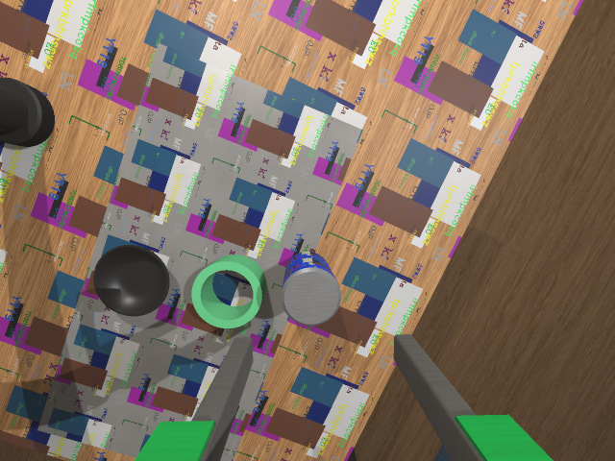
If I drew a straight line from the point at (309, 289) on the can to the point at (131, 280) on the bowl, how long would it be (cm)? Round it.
30 cm
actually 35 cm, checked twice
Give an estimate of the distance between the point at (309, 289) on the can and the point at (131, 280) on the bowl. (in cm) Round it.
35 cm
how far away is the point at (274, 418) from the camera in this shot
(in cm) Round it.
48 cm
